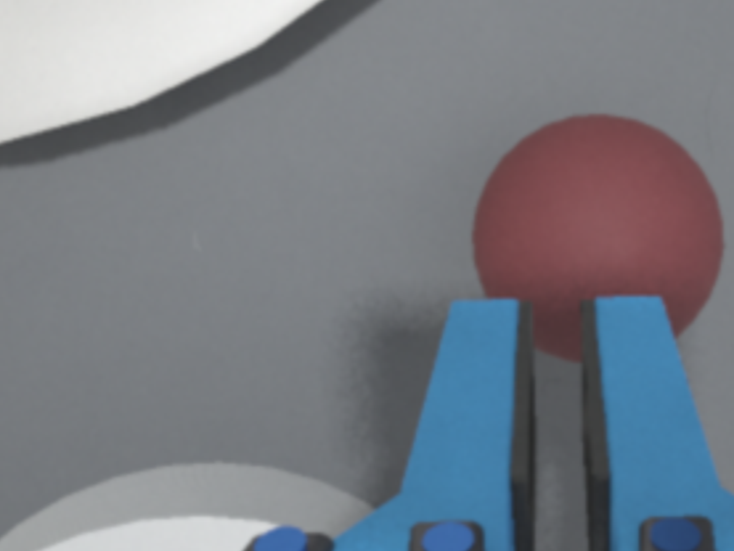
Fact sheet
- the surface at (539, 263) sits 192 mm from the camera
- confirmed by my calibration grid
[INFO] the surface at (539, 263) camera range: 192 mm
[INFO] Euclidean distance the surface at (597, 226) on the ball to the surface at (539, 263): 14 mm
